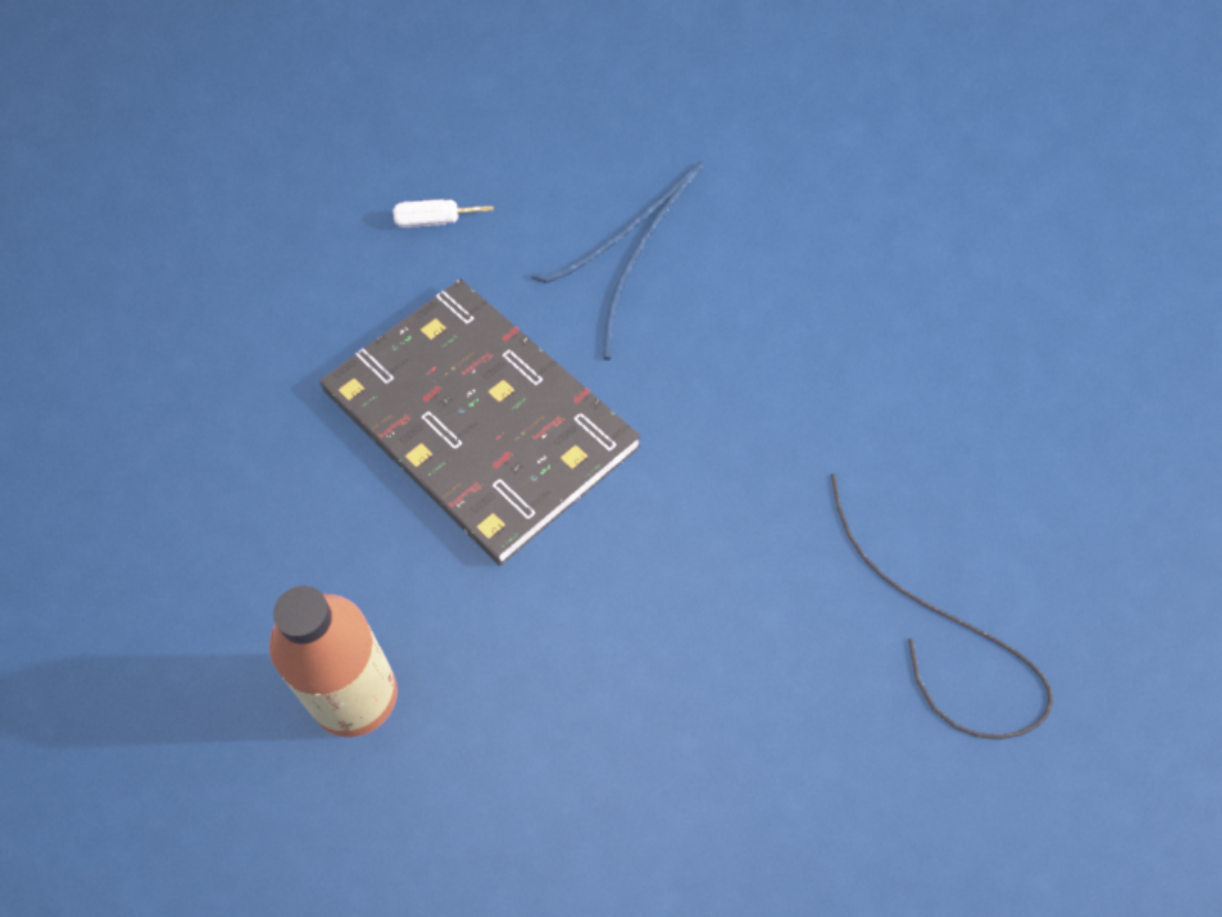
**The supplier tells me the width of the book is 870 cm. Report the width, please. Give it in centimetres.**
That 870 cm doesn't fit this picture. I'd estimate 14.3 cm.

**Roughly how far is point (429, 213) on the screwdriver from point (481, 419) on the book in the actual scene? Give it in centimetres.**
20.9 cm

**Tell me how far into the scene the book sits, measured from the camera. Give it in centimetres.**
85 cm

